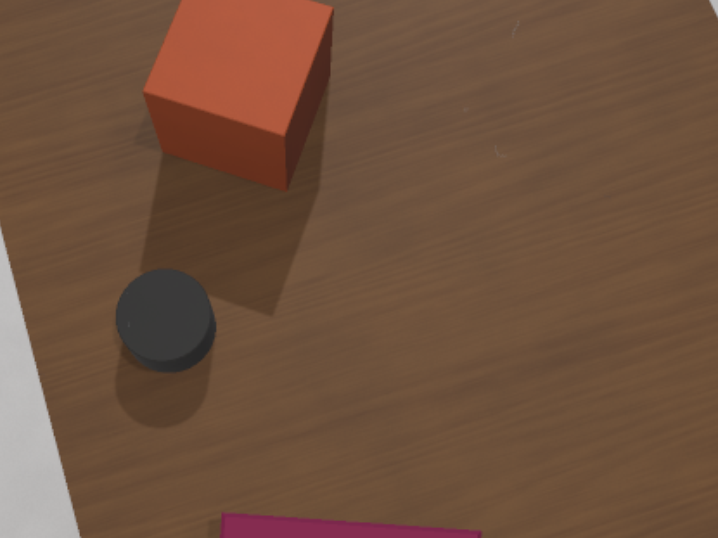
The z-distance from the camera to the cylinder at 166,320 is 362 mm.
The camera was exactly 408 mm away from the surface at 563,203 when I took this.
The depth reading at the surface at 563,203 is 408 mm.
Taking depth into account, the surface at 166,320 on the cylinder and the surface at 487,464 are 130 mm apart.
